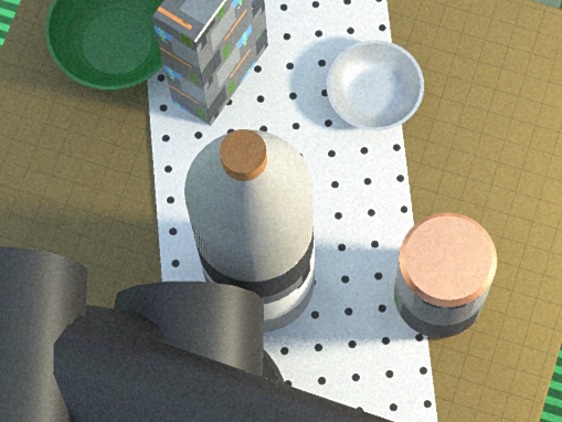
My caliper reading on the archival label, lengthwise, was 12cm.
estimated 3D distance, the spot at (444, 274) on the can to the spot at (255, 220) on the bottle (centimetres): 20
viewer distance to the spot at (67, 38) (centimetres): 143
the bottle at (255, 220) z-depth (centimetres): 112
